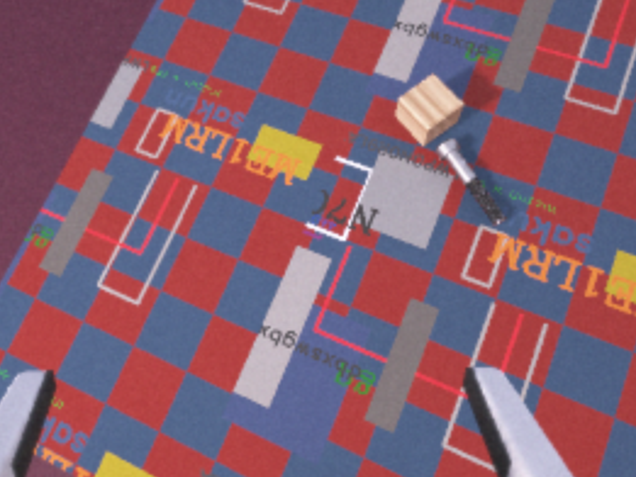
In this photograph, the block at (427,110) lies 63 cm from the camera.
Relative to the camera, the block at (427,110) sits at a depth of 63 cm.
